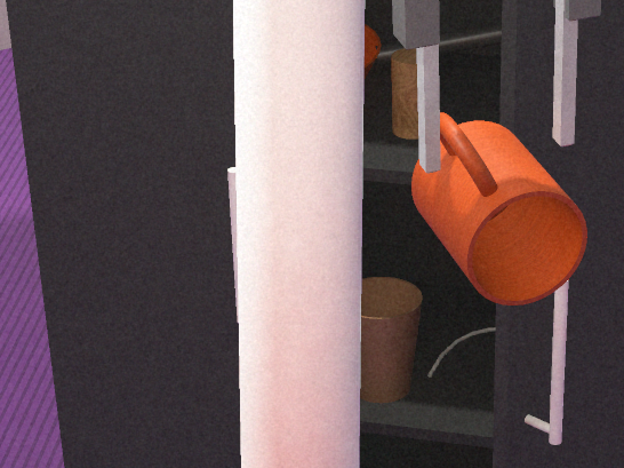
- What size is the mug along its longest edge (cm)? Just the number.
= 10.1
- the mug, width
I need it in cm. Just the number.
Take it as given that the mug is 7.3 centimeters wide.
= 7.3
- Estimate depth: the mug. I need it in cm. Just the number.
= 110.7
